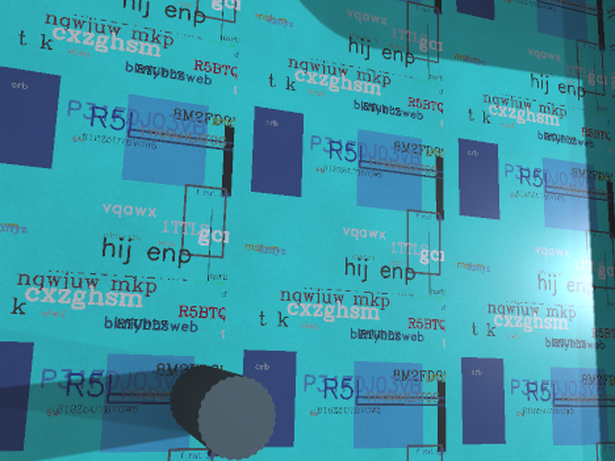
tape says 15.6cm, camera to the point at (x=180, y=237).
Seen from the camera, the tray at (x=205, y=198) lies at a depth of 16cm.
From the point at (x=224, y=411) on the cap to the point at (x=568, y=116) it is 15.7cm.
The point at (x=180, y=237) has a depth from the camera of 15.6cm.
